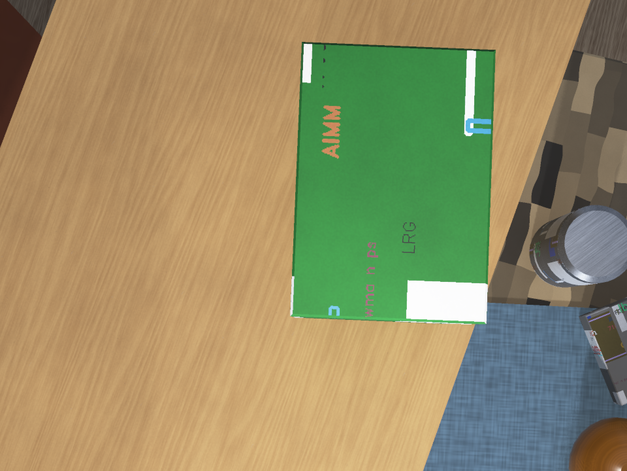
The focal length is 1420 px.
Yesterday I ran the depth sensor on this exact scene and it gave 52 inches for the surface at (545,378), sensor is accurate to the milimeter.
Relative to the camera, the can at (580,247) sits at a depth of 46 inches.
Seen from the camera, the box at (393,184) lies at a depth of 22.6 inches.
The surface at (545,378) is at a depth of 52 inches.
